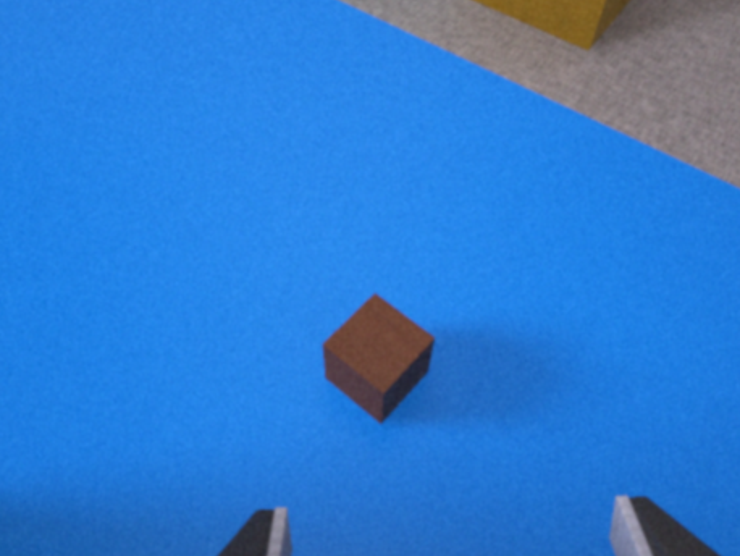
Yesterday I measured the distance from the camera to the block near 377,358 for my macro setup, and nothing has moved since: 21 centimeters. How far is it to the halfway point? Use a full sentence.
It works out to 10.5 centimeters.
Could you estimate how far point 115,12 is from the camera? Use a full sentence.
The camera is separated from point 115,12 by 33.5 centimeters.
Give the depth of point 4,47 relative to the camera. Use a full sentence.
The camera sees point 4,47 at a depth of 32 centimeters.
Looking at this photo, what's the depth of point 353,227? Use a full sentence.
The scene depth at point 353,227 is 26.7 centimeters.
